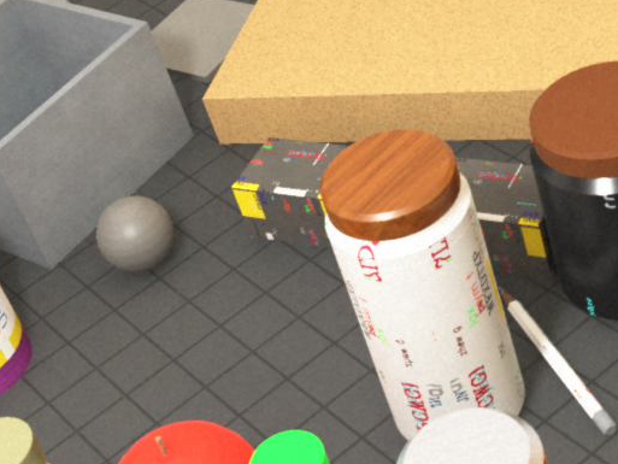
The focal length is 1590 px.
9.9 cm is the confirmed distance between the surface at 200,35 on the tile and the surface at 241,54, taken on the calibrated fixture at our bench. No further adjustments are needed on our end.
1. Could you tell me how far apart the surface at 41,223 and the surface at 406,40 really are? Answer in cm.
23.8 cm
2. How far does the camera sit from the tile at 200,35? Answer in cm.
106.8 cm
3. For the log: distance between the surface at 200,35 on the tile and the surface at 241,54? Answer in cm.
9.9 cm
